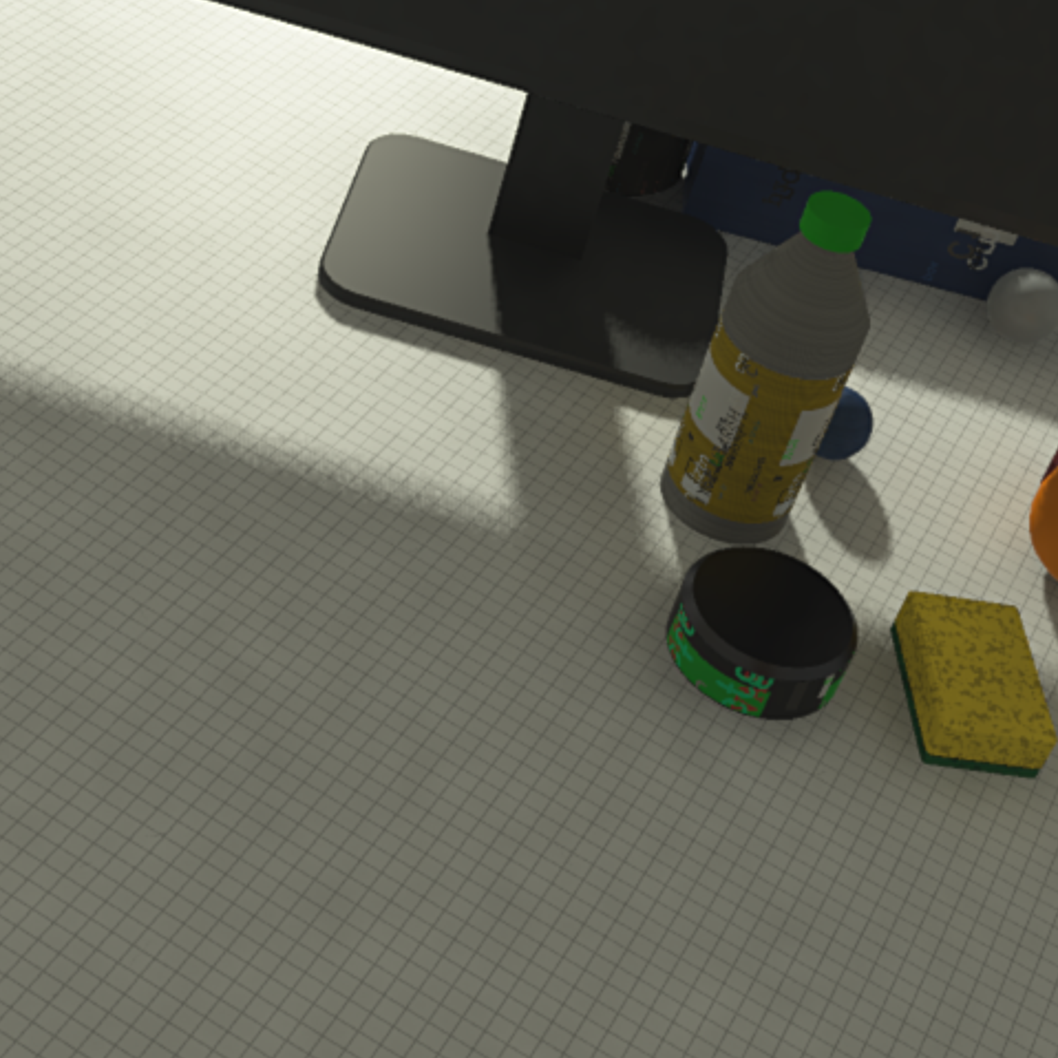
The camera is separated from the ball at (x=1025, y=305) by 125.1 centimeters.
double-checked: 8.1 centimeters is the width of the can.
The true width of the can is 8.1 centimeters.
